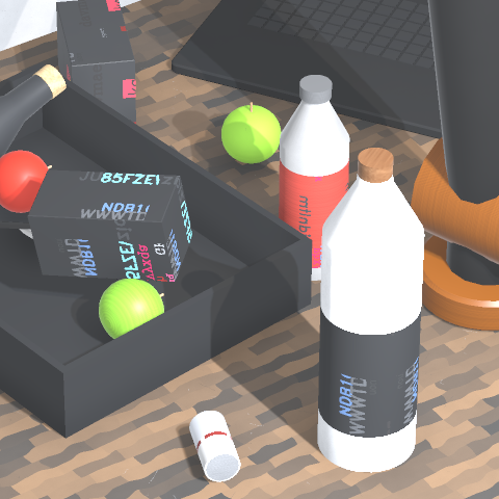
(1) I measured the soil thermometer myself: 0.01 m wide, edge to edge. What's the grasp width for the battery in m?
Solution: 0.03 m
